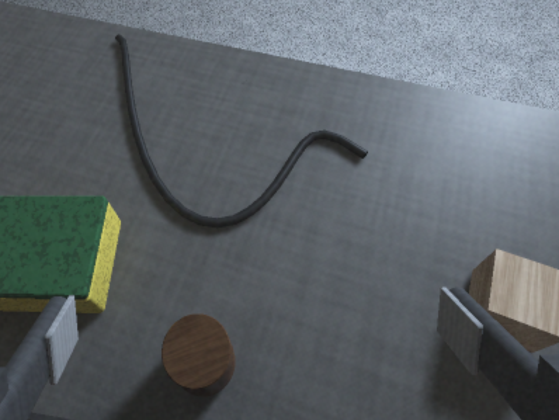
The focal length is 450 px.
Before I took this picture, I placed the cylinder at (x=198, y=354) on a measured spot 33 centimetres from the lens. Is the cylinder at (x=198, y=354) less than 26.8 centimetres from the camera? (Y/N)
N
